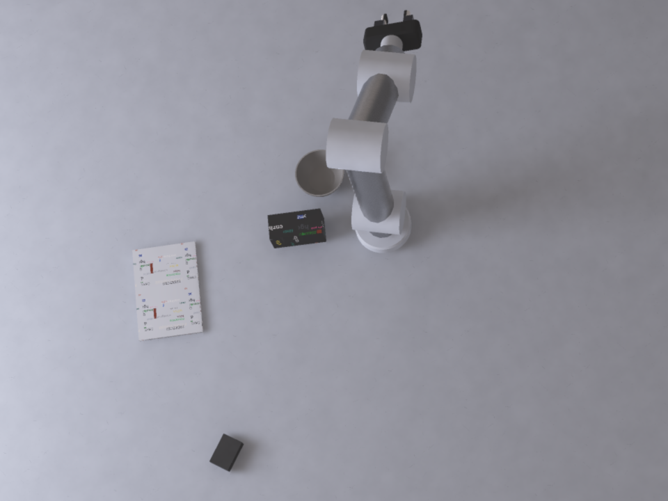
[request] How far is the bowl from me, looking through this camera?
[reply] 12.6 ft
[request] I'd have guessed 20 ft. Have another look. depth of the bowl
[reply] 12.6 ft
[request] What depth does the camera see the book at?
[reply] 12.5 ft
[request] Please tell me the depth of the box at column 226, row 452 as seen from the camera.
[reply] 12 ft
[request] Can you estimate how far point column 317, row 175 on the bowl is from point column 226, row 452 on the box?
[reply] 2.3 ft
